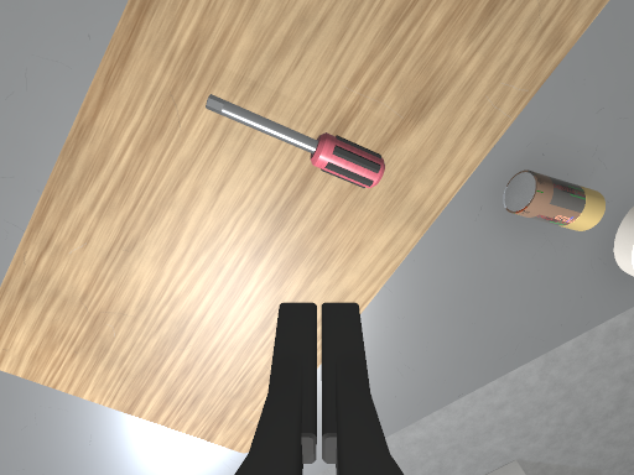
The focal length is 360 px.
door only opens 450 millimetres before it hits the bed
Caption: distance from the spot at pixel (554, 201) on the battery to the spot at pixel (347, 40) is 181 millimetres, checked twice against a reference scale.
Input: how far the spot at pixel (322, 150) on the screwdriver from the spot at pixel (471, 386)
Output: approx. 284 millimetres
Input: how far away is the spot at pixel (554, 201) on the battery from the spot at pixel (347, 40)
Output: 181 millimetres
